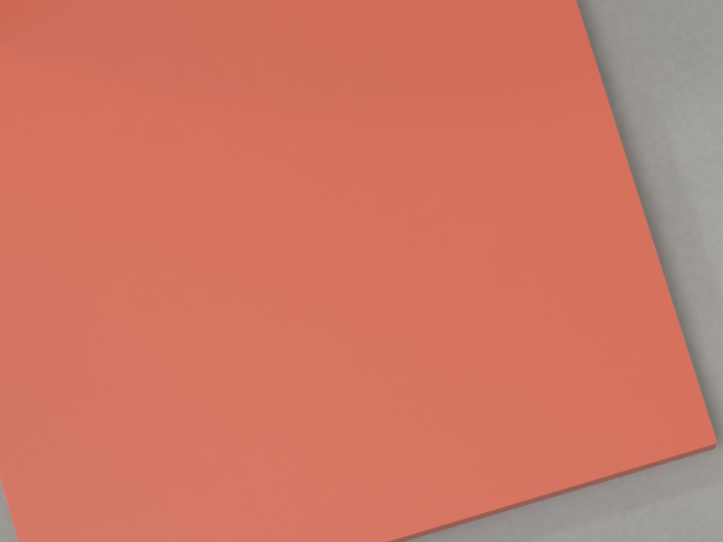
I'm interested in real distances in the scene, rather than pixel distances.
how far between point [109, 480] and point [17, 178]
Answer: 4 centimeters
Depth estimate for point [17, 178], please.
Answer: 58.4 centimeters
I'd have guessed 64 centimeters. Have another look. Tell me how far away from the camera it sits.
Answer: 58.4 centimeters
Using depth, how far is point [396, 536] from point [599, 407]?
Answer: 3 centimeters
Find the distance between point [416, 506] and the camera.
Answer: 57.5 centimeters
